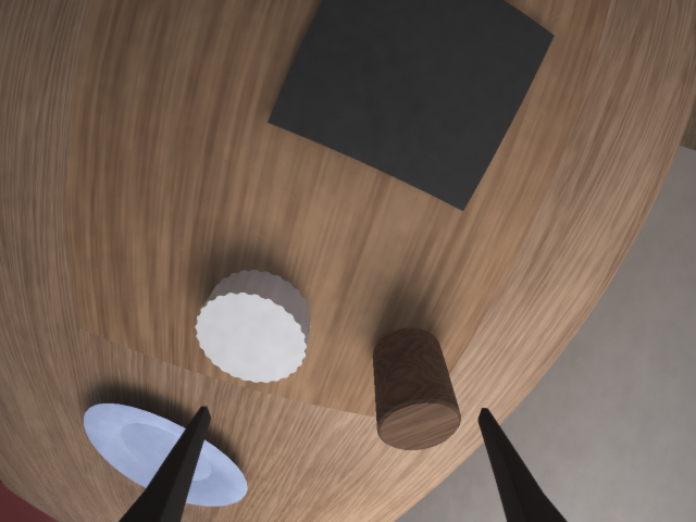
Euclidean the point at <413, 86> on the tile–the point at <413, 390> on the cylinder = 13 cm
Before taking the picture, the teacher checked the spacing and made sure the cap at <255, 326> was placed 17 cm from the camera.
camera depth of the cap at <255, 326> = 17 cm
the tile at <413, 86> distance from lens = 14 cm
